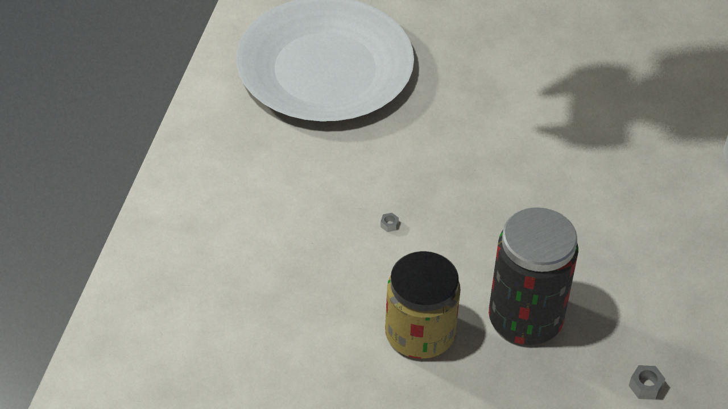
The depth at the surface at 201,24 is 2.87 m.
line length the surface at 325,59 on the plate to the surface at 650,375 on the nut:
0.61 m
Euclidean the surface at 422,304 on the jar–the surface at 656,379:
0.27 m
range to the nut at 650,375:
1.64 m
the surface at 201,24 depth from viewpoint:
2.87 m
